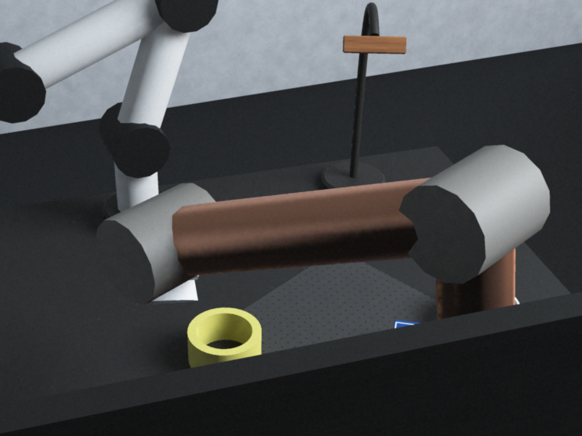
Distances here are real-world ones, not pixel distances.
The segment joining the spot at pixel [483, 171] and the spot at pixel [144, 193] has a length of 88.4 cm.
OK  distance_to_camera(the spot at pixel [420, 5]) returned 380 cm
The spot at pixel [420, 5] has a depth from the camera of 380 cm.
